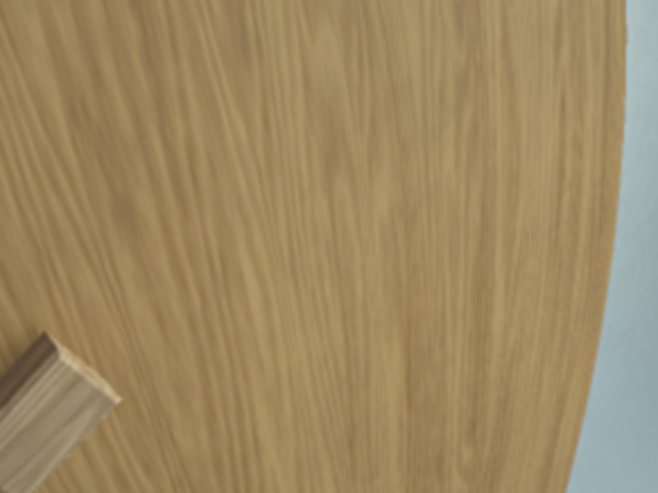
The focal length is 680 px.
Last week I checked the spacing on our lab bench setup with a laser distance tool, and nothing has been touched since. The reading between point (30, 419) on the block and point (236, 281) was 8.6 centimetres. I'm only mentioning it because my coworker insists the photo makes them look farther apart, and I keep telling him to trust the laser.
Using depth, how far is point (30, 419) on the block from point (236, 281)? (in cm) 8.6
